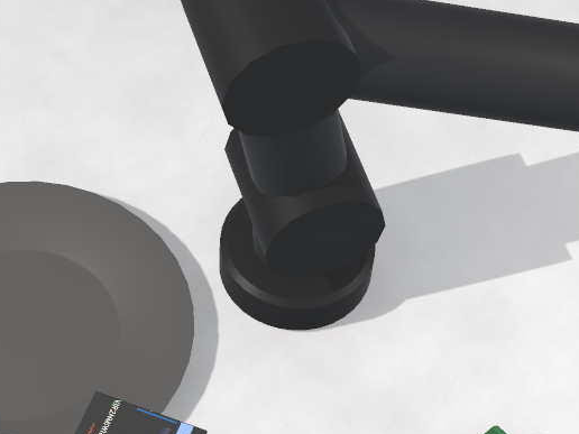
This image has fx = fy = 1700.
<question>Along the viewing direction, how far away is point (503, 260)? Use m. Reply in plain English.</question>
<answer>Estimated at 1.159 m.</answer>
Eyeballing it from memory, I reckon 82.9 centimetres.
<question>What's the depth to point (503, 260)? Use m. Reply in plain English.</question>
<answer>Point (503, 260) sits about 1.159 m away.</answer>
